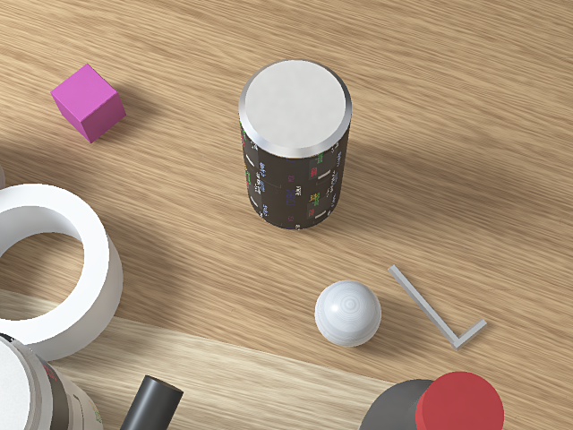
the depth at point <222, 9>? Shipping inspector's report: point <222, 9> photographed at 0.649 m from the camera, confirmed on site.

0.649 m.

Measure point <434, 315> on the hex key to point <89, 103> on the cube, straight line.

0.278 m.

